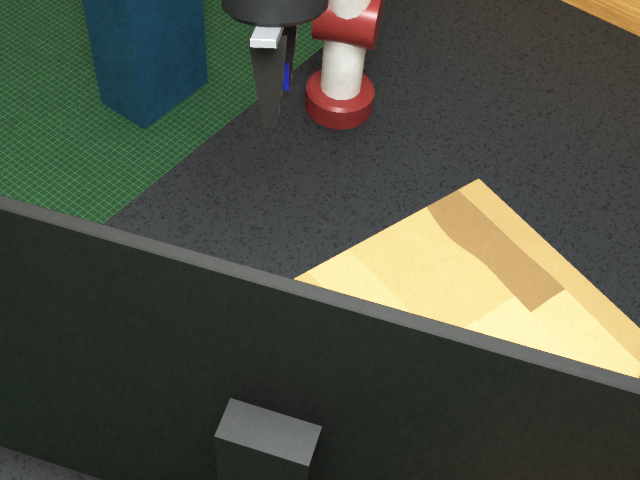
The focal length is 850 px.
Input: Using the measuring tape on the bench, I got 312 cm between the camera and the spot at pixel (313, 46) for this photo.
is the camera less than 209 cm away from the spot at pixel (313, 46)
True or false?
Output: false
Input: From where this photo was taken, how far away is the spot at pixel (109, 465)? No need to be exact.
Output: 83 cm
